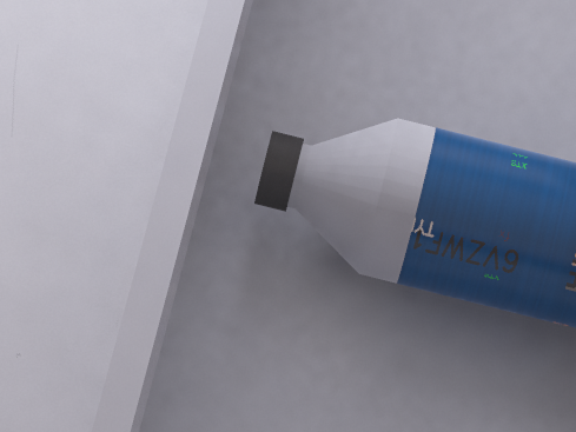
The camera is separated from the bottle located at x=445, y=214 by 1.86 metres.
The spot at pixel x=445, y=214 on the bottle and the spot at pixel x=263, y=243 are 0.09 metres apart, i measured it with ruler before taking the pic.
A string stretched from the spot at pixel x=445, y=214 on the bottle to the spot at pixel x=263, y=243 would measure 0.09 metres.
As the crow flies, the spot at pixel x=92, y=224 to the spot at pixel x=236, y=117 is 0.08 metres.
